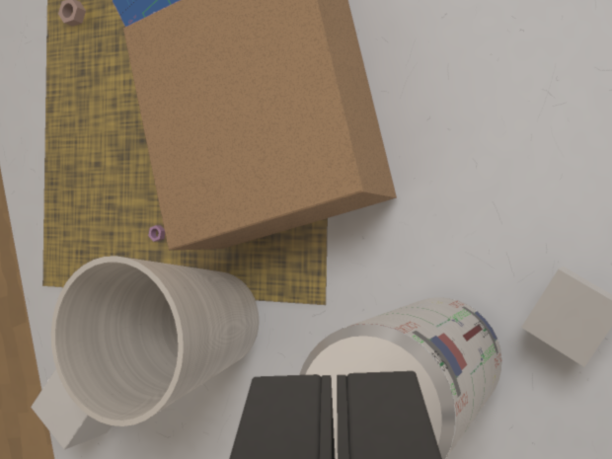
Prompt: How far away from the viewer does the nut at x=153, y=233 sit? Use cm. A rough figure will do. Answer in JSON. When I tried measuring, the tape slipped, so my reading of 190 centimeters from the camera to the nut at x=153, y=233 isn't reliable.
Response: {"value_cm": 43}

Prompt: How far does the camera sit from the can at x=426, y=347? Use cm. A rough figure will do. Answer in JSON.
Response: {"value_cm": 23}

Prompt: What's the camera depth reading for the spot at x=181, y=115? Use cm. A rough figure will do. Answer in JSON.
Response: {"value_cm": 36}

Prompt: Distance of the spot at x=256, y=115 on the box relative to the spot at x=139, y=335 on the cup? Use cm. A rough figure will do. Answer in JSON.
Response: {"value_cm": 16}

